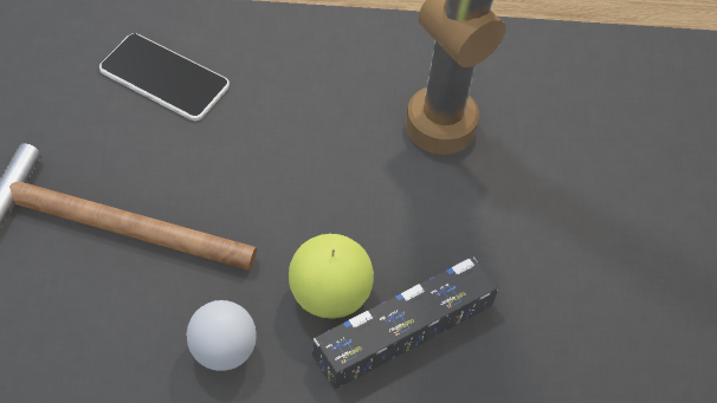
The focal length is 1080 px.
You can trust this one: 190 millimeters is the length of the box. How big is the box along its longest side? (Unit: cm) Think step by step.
True size = 19.0 cm (from the question)
Answer: 19.0 cm
